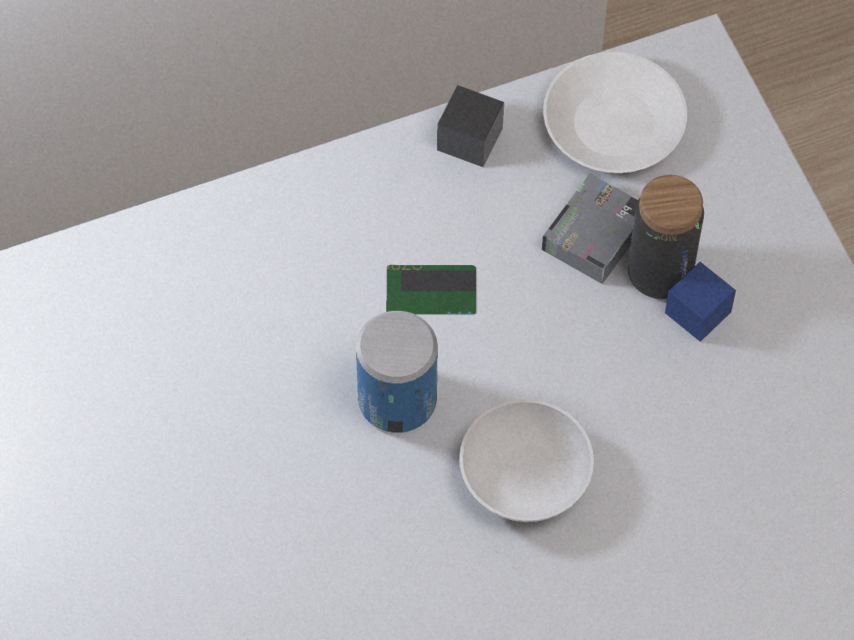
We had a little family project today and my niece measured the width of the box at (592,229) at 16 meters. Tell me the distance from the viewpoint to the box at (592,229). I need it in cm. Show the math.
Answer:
16 meters can't be right, so I'll go by the picture.
Real size ≈ 7.3 cm
Endpoints: (563, 210), (628, 247)
Size in the image = √((628 - 563)² + (247 - 210)²) = 75 px
Focal length ≈ 2730 px
Depth = focal length × real size / size in the image = 2730 × 7.3 / 75 = 265.7 cm
